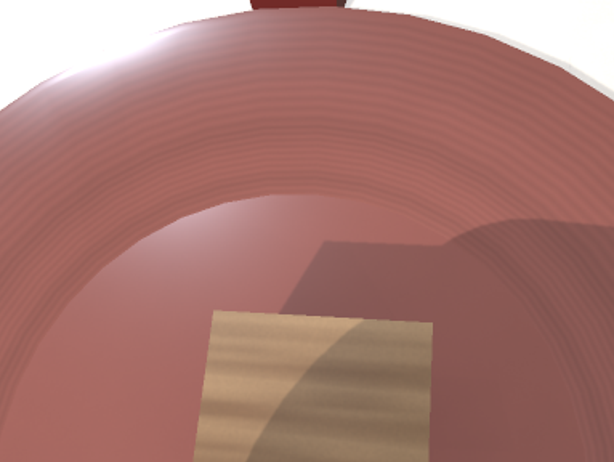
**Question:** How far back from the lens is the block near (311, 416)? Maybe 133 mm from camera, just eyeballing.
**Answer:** It's 126 mm away.

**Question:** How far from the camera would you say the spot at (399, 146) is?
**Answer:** Somewhere near 187 mm.

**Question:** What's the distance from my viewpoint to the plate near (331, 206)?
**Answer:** Depth: 189 mm.

